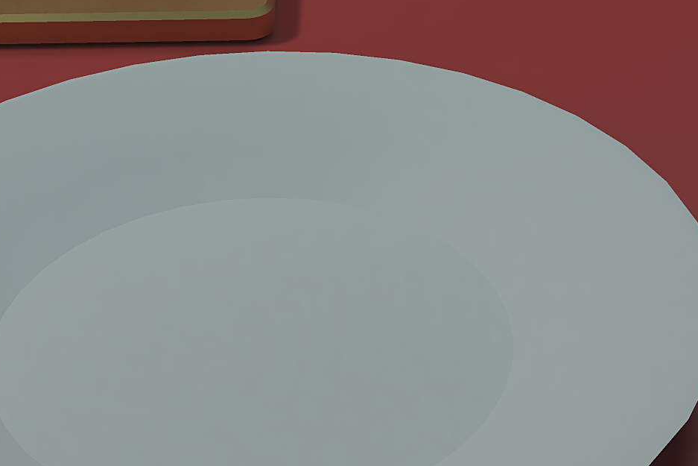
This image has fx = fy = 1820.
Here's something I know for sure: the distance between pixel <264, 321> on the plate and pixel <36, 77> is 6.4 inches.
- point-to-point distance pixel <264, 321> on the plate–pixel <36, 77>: 6.4 inches
